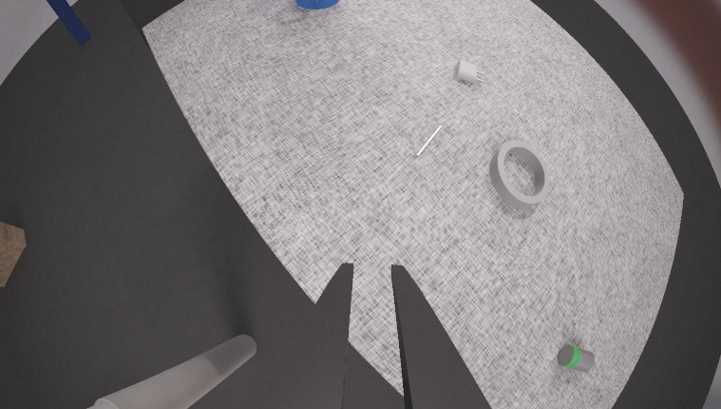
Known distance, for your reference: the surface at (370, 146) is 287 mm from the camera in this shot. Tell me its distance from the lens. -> 287 mm.
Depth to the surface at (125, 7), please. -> 267 mm.
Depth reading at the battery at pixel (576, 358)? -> 212 mm.
